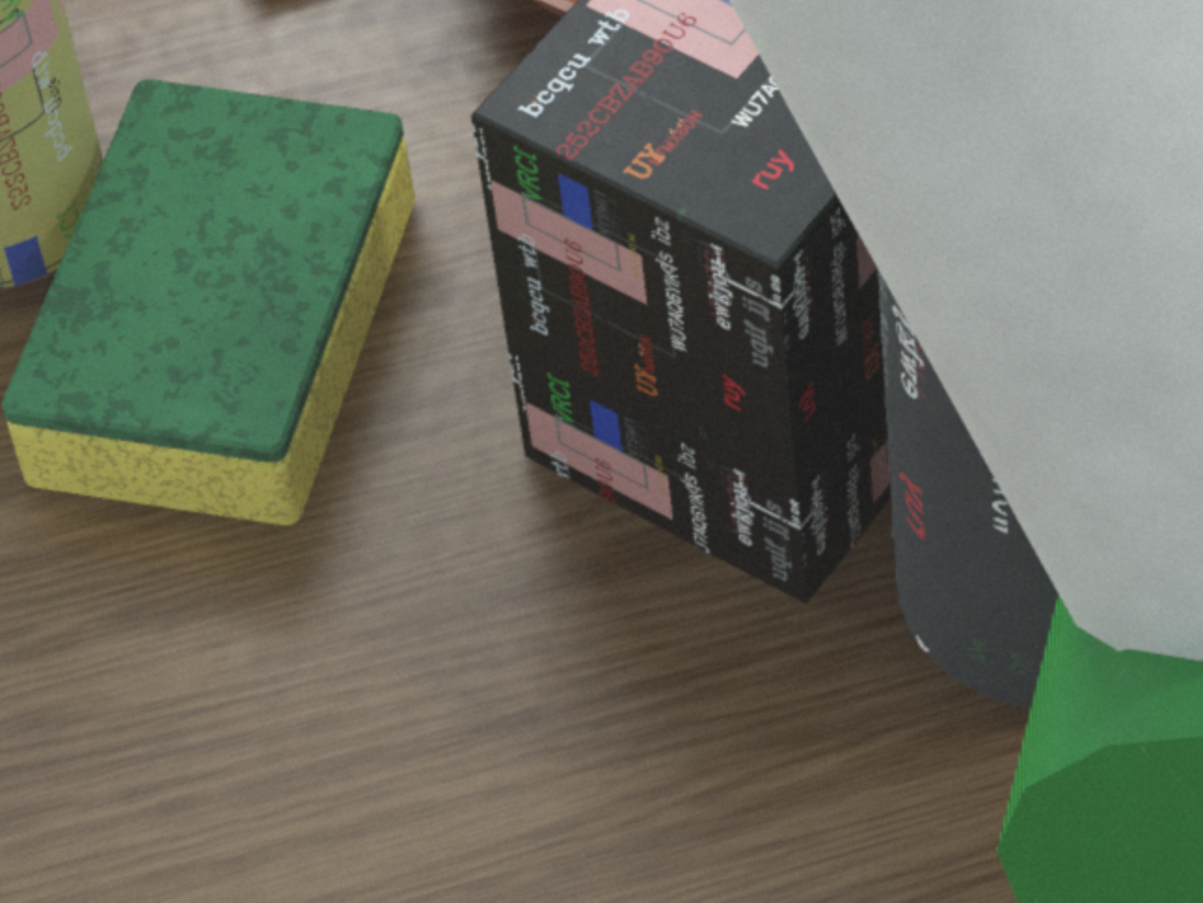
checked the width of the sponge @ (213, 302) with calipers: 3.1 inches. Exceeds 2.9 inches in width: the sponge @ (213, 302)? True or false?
True.

